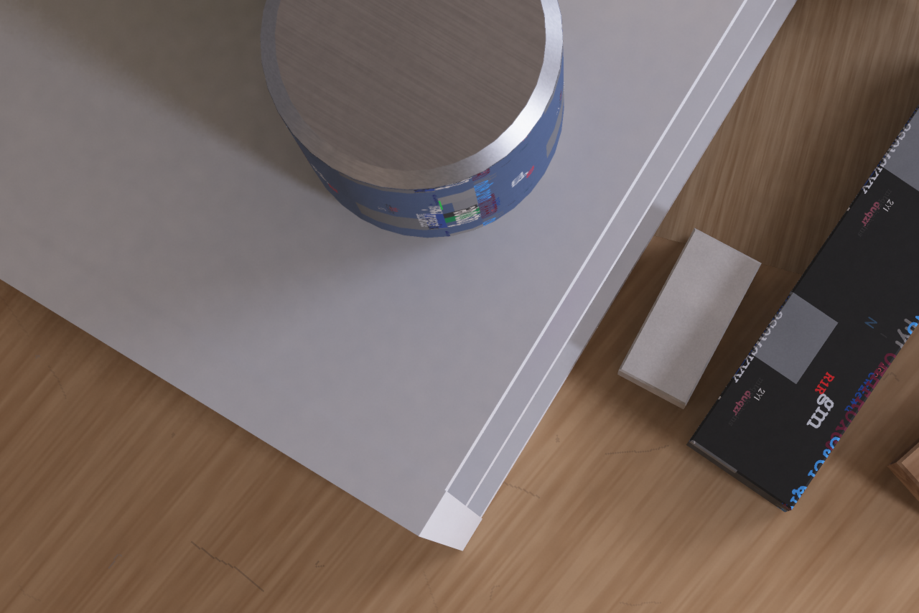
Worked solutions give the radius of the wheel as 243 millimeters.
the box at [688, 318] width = 29 millimeters
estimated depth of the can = 730 millimeters
